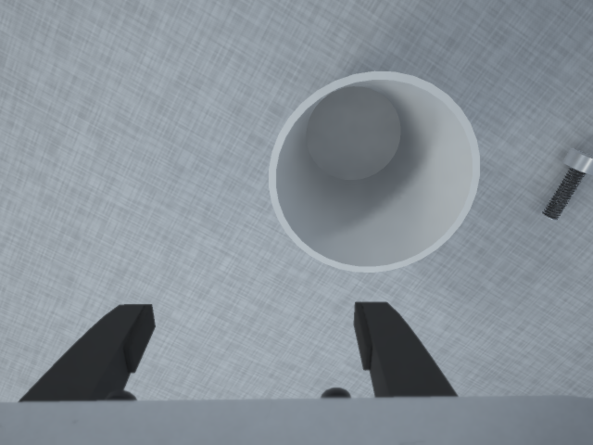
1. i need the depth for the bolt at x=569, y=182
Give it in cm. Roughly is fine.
26 centimetres
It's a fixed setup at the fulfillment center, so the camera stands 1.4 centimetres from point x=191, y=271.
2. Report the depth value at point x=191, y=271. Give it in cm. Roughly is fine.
About 30 centimetres, going by the photo. Is 1.4 centimetres a typo?
